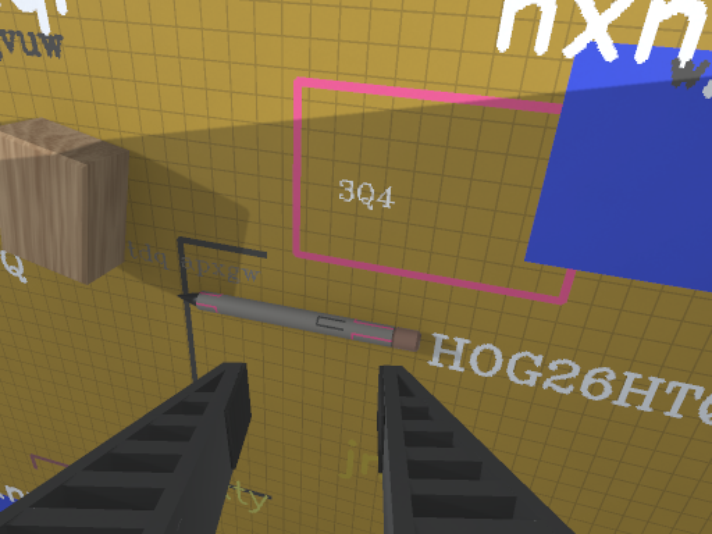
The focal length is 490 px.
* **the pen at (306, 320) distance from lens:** 174 mm
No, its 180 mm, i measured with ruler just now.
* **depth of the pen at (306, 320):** 180 mm
